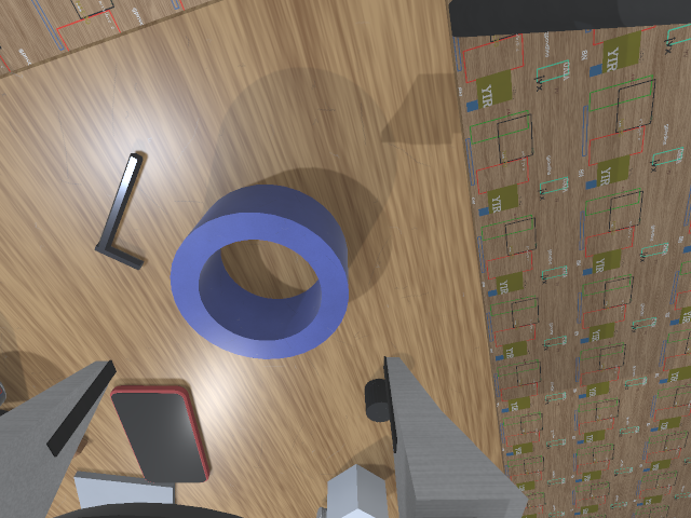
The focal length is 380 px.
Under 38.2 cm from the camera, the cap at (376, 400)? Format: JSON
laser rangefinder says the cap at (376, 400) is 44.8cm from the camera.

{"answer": false}

